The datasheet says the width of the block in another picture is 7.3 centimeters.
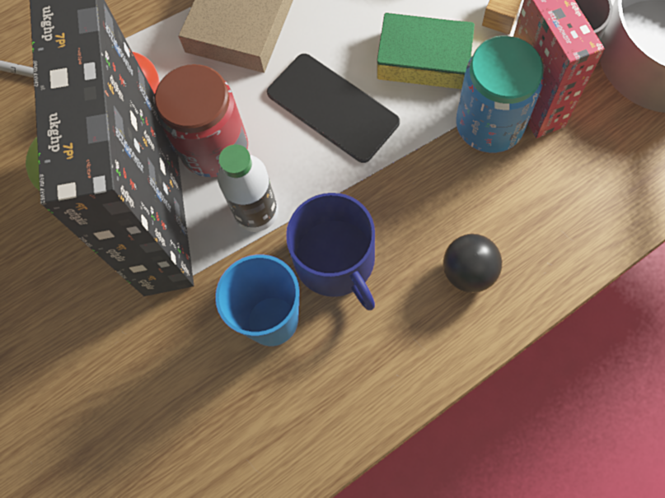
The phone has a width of 7.6 centimeters.
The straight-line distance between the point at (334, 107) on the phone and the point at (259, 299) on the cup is 24.5 centimeters.
